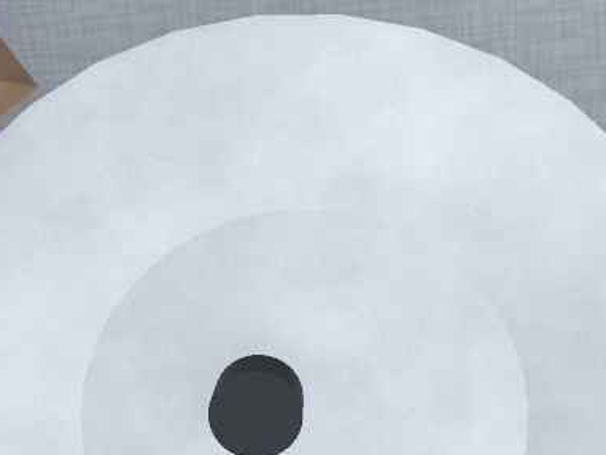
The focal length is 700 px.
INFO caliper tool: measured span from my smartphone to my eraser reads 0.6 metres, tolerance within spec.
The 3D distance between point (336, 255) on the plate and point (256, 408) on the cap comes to 0.05 metres.
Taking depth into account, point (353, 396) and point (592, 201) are 0.09 metres apart.
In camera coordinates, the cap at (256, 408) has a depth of 0.21 metres.
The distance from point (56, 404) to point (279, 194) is 0.1 metres.
